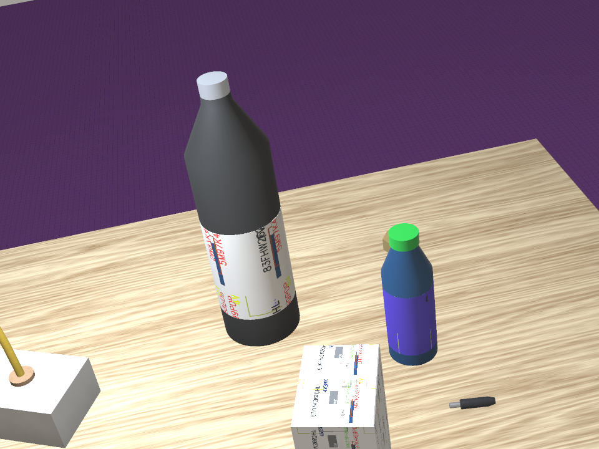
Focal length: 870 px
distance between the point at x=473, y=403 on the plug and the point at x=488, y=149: 504 mm
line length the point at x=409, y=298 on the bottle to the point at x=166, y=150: 2593 mm
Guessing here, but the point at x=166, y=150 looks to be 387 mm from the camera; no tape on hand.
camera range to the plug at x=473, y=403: 861 mm
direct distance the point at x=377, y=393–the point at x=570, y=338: 320 mm
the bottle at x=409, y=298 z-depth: 873 mm
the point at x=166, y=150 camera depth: 3365 mm
